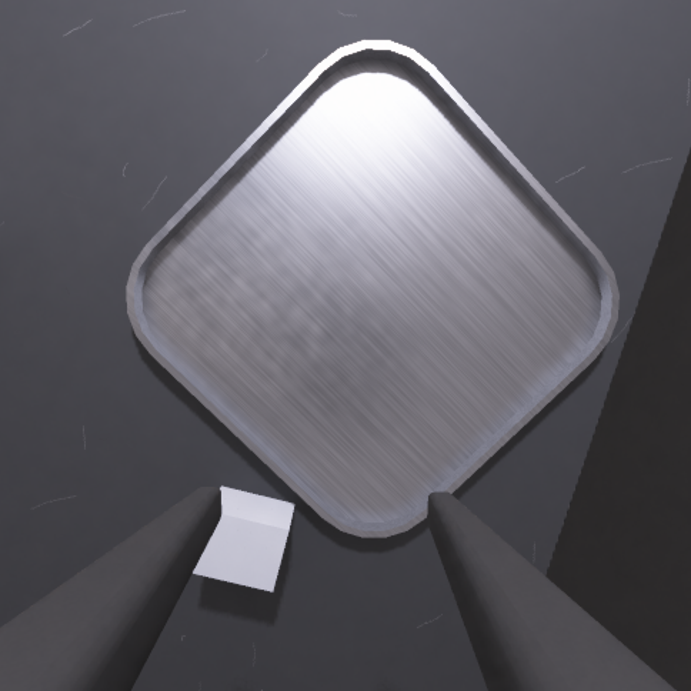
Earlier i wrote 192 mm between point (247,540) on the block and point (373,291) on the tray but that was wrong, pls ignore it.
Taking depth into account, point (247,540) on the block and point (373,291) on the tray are 156 mm apart.
